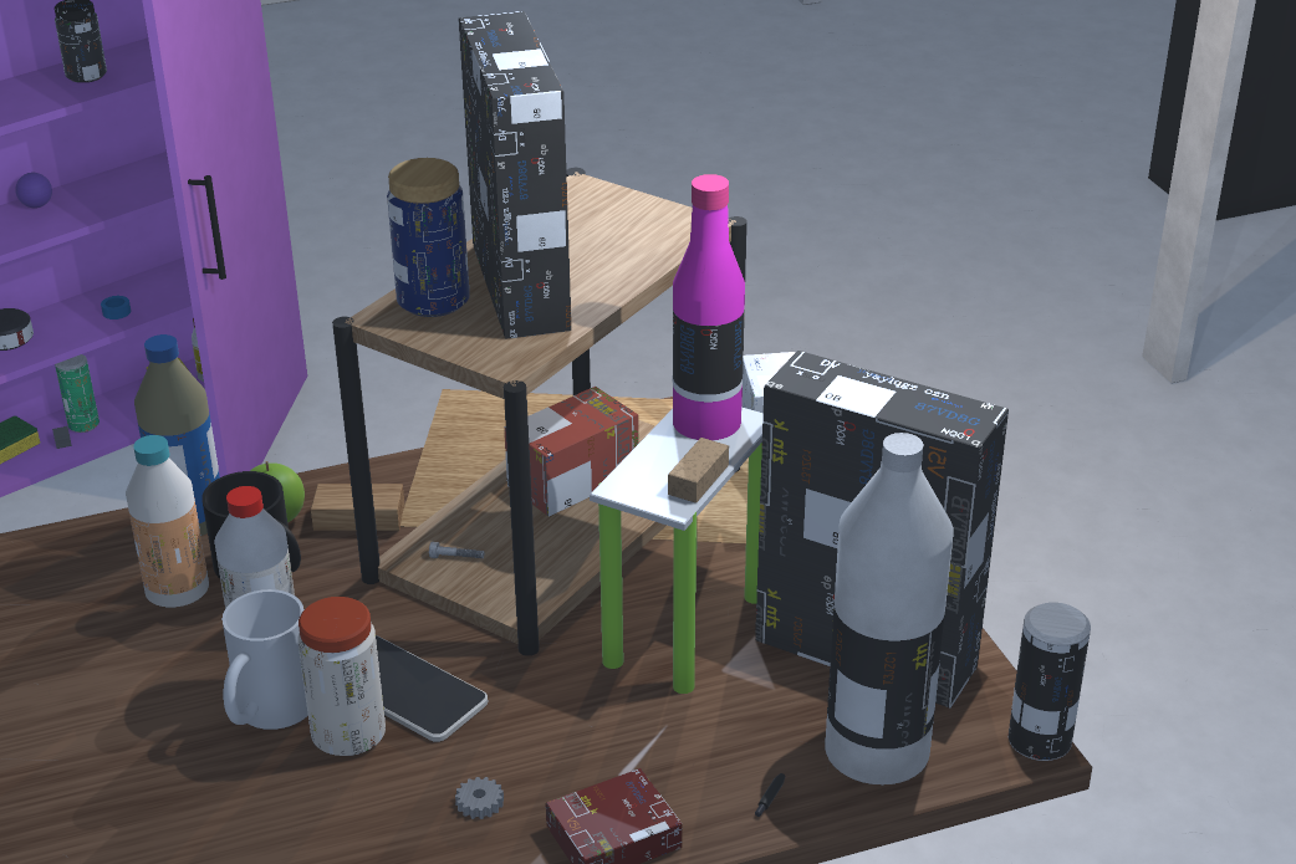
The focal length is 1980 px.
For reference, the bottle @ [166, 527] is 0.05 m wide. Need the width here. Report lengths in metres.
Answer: 0.05 m
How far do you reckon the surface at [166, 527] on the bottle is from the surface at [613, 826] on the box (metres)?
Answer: 0.45 m
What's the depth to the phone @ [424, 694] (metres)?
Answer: 1.51 m
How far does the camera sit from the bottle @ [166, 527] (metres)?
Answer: 1.56 m
